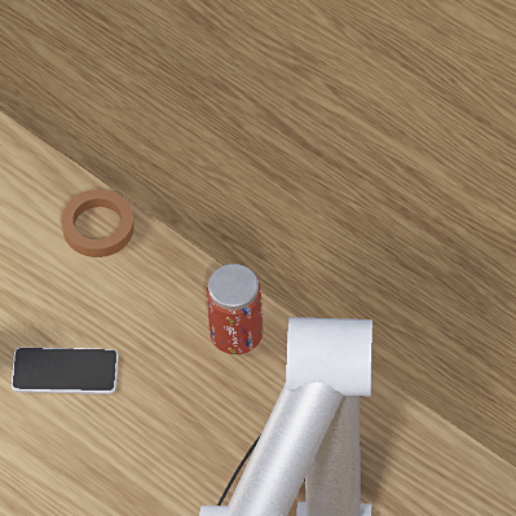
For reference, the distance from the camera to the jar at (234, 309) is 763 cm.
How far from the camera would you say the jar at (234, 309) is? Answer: 763 cm
